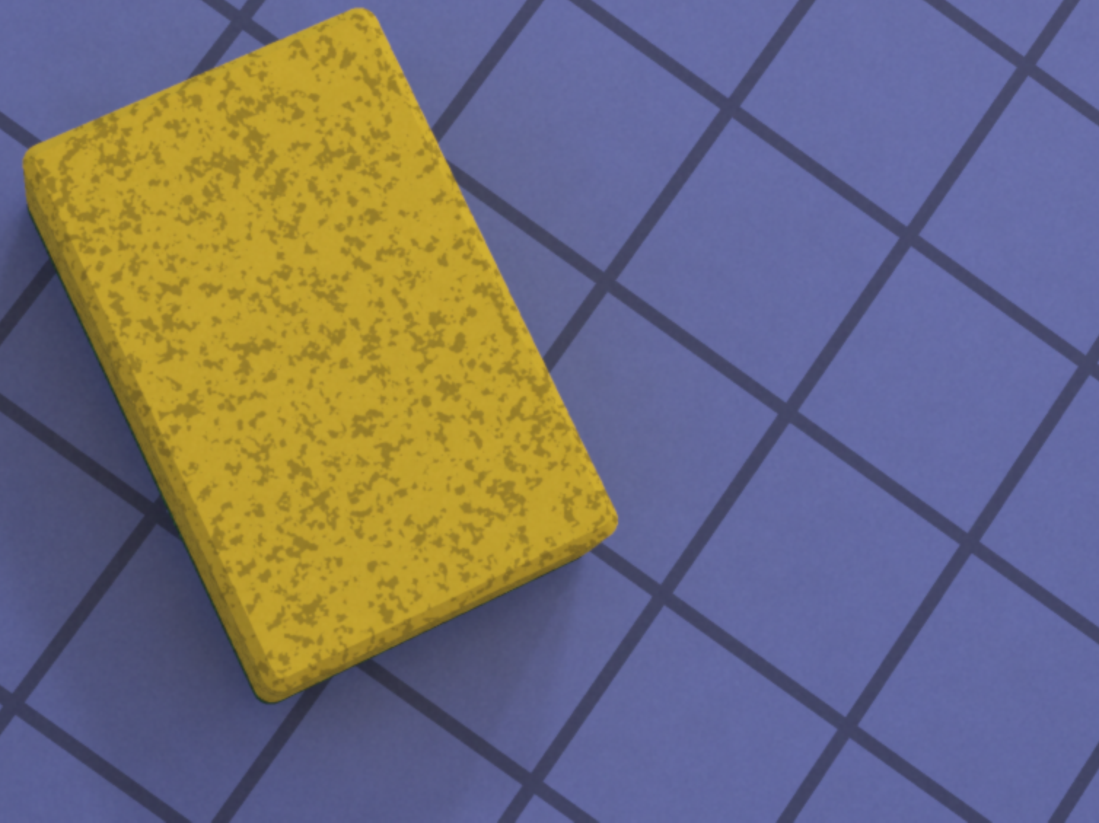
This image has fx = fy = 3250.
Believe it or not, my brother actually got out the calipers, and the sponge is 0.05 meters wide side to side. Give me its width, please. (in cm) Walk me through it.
Real size ≈ 5.0 cm (given)
There's nothing to calculate: the width is 5.0 cm.
